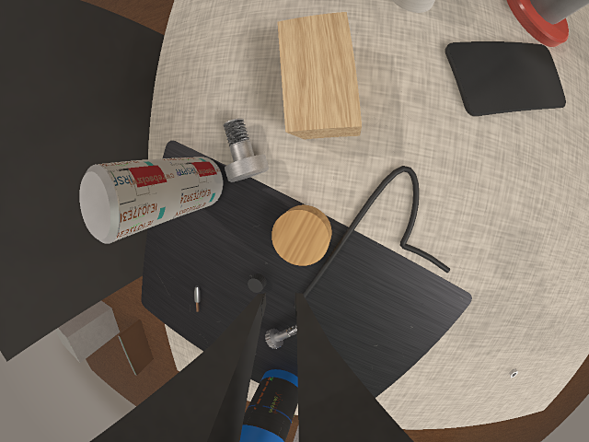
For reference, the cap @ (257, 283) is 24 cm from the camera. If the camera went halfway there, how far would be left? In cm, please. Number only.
12
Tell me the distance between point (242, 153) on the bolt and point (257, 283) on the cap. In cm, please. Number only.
13
